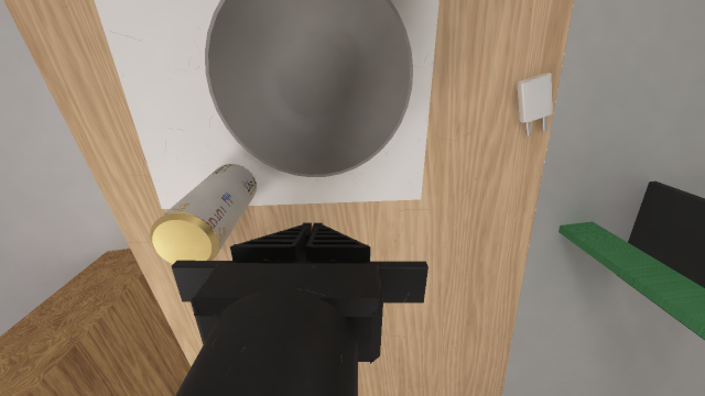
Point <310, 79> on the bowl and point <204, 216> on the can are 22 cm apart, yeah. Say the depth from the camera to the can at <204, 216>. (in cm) 29.1
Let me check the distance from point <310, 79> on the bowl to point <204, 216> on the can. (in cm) 22
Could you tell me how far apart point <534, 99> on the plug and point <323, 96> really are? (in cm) 29.2
